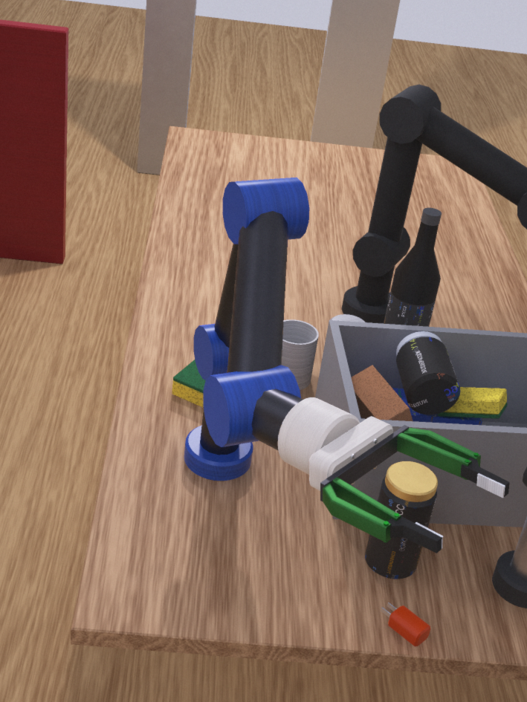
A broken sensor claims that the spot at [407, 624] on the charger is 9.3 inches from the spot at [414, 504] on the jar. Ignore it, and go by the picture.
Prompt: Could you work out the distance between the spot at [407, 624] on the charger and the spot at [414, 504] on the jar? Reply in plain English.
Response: Approximately 5.8 inches.

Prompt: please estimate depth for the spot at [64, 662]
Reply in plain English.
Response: Roughly 77.1 inches.

